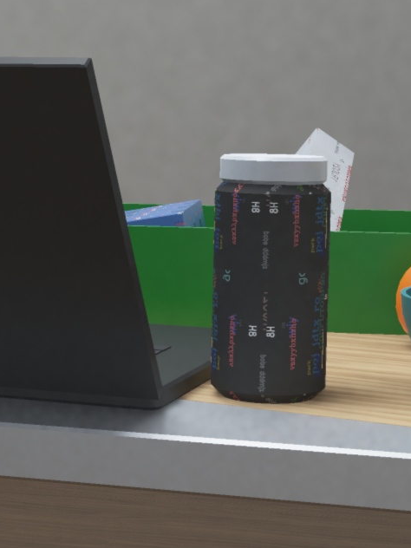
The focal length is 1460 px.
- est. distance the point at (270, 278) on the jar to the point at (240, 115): 3.418 meters.
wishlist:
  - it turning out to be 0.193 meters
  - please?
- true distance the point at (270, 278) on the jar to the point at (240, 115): 3.418 meters.
